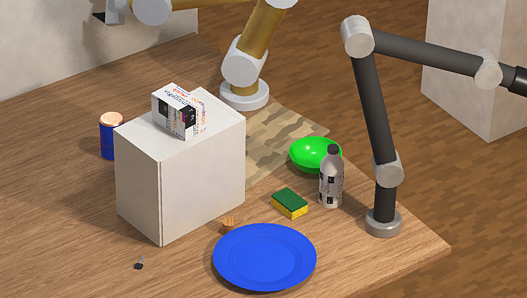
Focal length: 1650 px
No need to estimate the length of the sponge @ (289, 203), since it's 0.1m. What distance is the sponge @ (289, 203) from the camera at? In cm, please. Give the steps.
Physical size = 10.0 cm (given)
Edges: (275, 192), (303, 213)
Size in pixels = sqrt((303 - 275)^2 + (213 - 192)^2) = 35 px
Depth = focal length * physical size / size in pixels = 1650 * 10.0 / 35 = 471.4 cm
